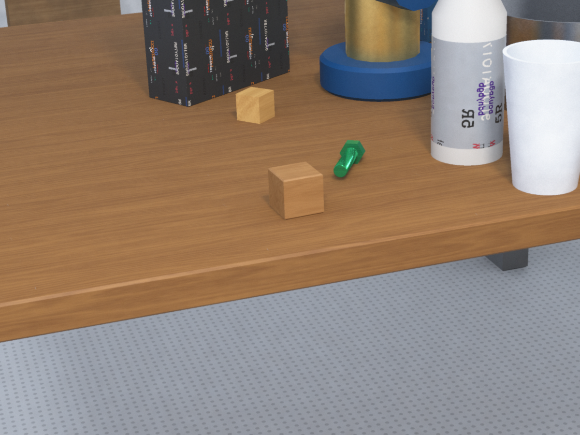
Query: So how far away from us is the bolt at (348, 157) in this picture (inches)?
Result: About 41.4 inches.
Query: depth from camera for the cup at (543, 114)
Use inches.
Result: About 37.9 inches.
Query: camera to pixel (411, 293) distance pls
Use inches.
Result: About 97.8 inches.
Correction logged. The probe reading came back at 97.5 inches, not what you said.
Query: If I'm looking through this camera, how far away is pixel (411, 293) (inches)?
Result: 97.5 inches.
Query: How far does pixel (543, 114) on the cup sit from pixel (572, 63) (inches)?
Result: About 1.8 inches.
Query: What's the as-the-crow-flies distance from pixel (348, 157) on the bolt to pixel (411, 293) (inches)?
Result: About 57.3 inches.
